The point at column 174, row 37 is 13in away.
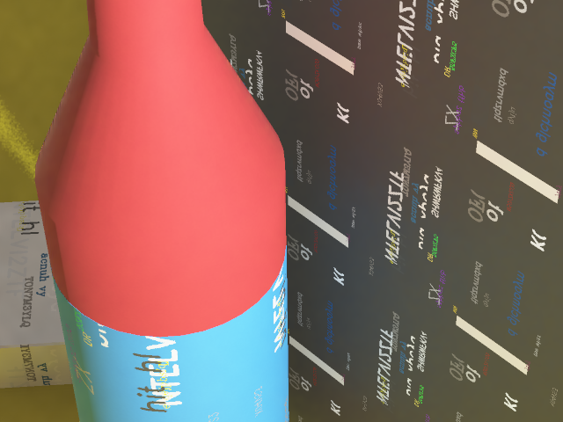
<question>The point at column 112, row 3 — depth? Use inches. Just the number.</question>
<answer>12.7</answer>
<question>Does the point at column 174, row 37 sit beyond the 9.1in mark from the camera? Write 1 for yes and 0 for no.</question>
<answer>1</answer>
